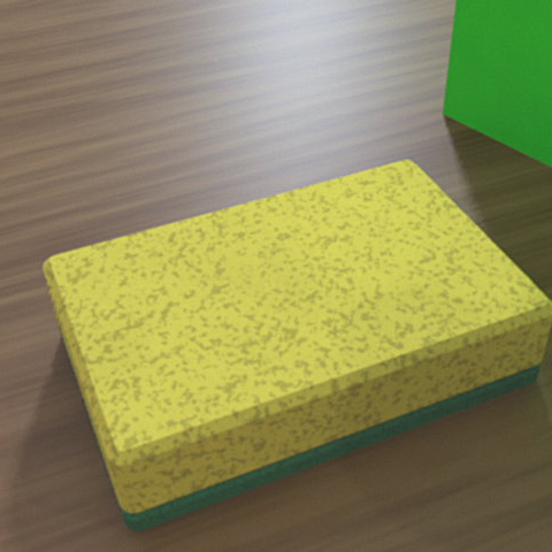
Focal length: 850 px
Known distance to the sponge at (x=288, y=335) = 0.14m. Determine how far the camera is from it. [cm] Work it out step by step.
Depth ~ 14.0 cm, as given
So the depth is 14.0 cm.
